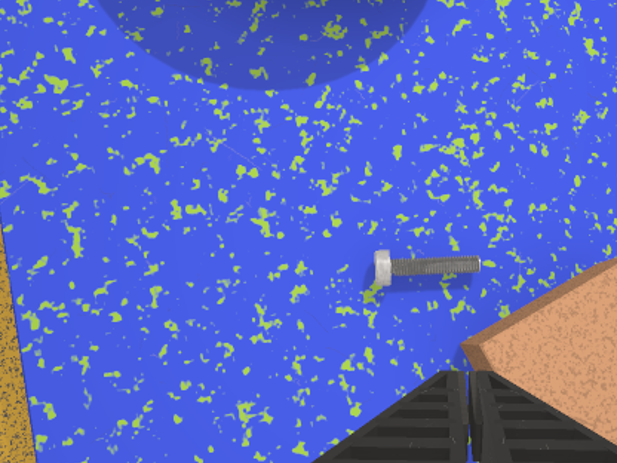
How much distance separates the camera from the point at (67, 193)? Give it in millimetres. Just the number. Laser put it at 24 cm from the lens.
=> 240
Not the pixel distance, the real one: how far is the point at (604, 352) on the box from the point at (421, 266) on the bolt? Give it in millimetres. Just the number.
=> 82
